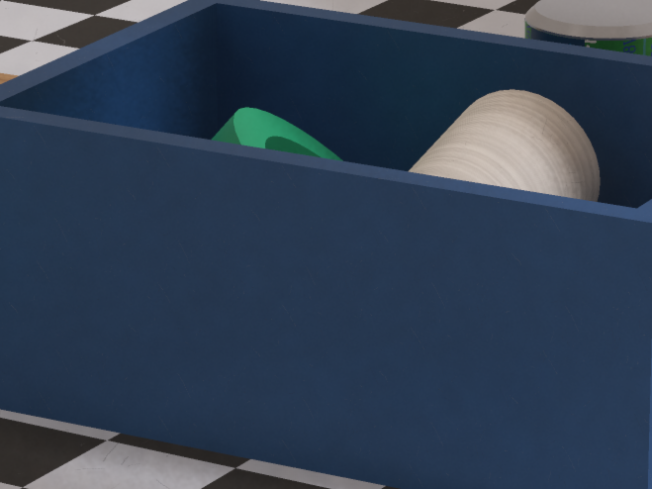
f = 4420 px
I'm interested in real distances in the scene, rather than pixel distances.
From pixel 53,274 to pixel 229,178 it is 0.1 meters.
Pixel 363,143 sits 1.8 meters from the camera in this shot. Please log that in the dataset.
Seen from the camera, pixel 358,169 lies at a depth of 1.6 meters.
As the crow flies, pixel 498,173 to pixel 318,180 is 0.1 meters.
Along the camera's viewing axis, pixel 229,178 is 1.6 meters out.
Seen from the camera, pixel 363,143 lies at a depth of 1.8 meters.
